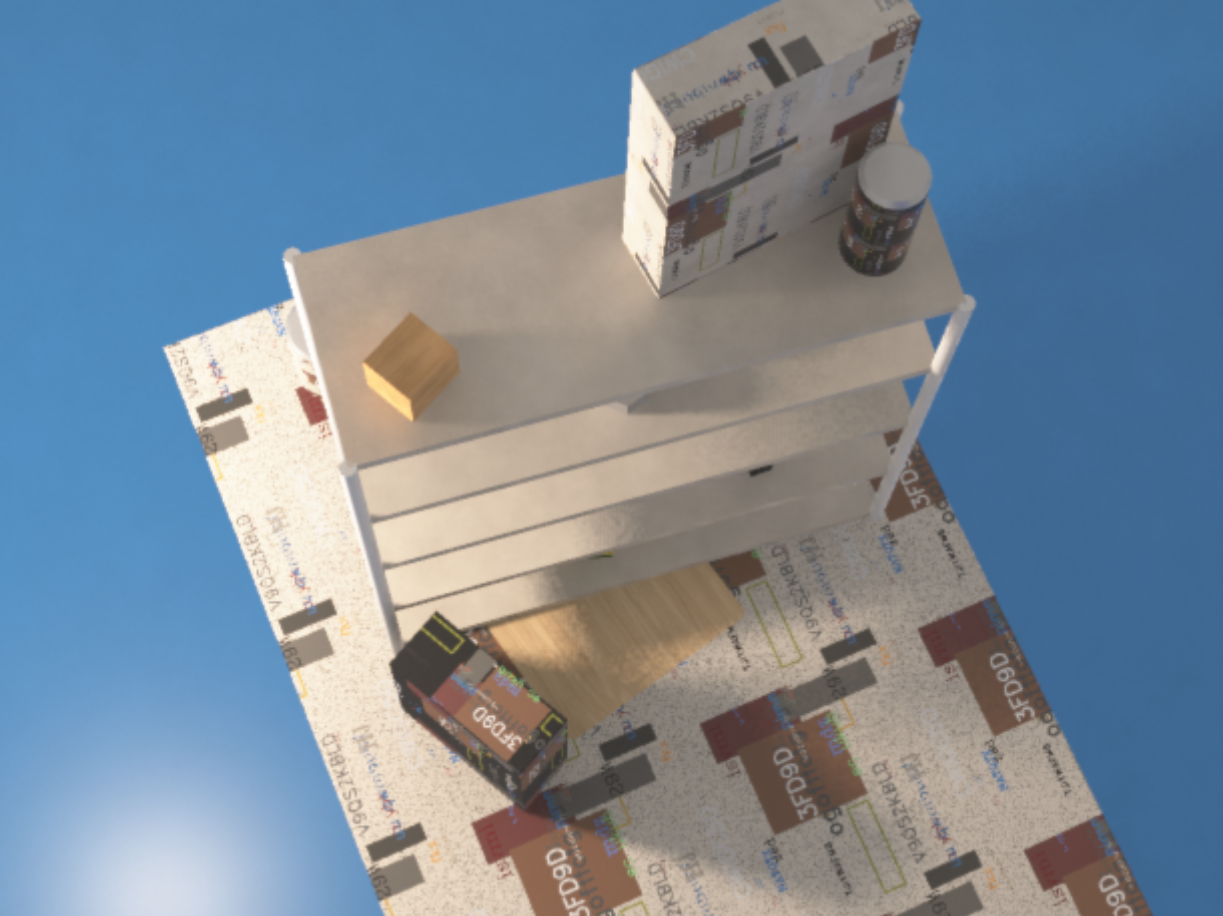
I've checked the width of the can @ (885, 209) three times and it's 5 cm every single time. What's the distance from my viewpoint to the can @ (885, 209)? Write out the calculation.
Real span = 5.0 cm, as given
Endpoints: (851, 200), (916, 218)
Span in the image = sqrt((916 - 851)^2 + (218 - 200)^2) = 67 px
Focal length ≈ 2340 px
Depth = focal length * real span / span in the image = 2340 * 5.0 / 67 = 174.6 cm
